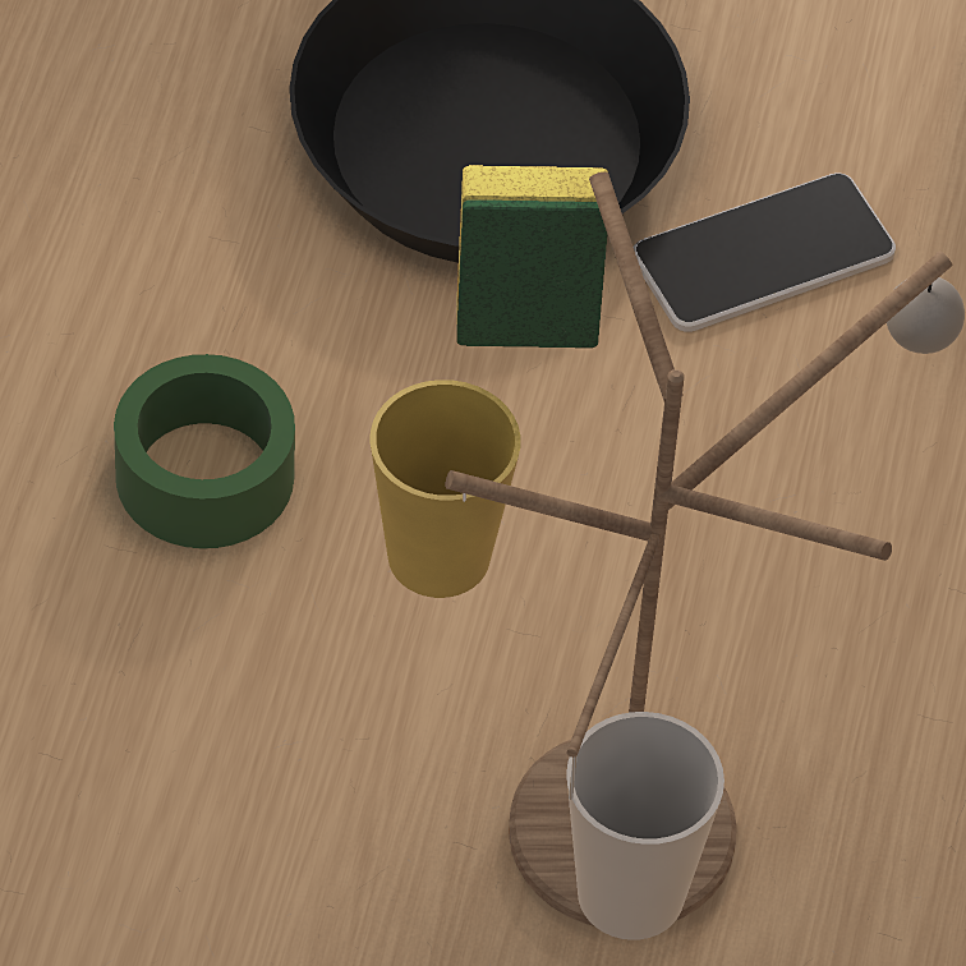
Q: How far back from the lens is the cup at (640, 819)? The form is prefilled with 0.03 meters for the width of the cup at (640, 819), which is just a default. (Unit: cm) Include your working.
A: Actual span ≈ 7.0 cm
Edges: (568, 802), (703, 846)
Apparent span = √((703 − 568)² + (846 − 802)²) = 142 px
Focal length ≈ 4880 px
Depth = focal length × actual span / apparent span = 4880 × 7.0 / 142 = 240.6 cm
